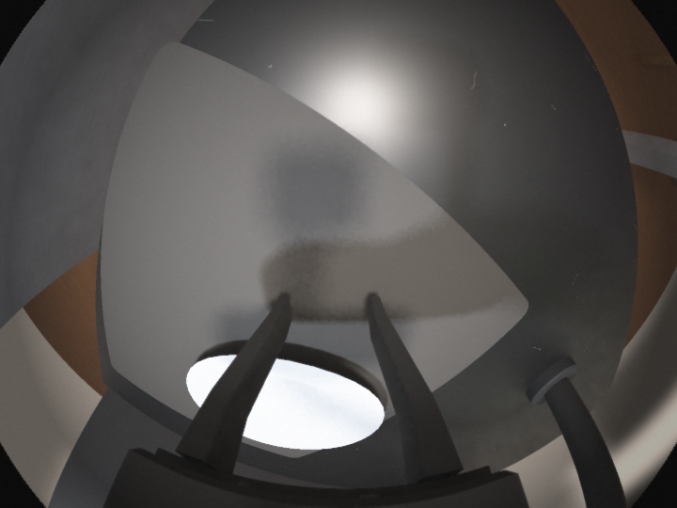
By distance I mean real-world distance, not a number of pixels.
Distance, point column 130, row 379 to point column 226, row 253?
32.6 centimeters
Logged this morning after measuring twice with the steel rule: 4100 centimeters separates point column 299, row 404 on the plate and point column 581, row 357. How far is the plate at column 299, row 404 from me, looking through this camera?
20.8 centimeters
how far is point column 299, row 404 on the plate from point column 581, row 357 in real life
I think there's been a mix-up: it looks like 42.5 centimeters, not 4100 centimeters.
